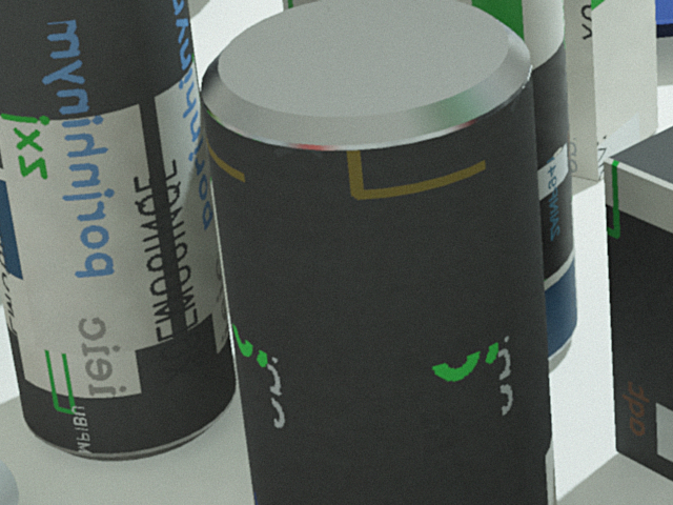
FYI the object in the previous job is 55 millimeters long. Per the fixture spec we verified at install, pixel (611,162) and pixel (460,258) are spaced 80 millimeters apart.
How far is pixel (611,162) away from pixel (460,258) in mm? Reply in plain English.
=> From what you told me, 80 millimeters.
